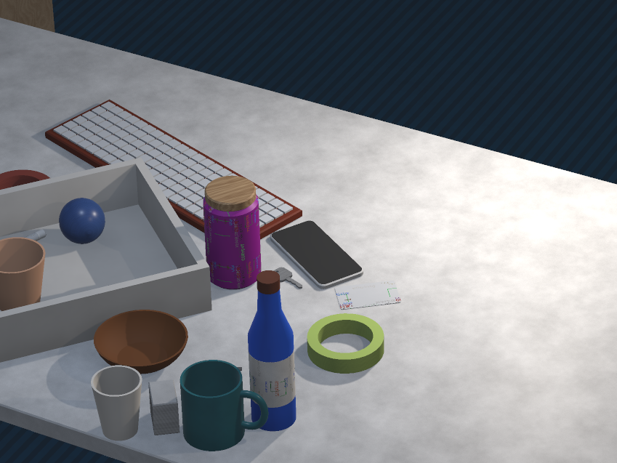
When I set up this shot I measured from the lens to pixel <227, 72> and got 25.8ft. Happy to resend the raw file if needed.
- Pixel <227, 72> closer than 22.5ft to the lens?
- Nope.
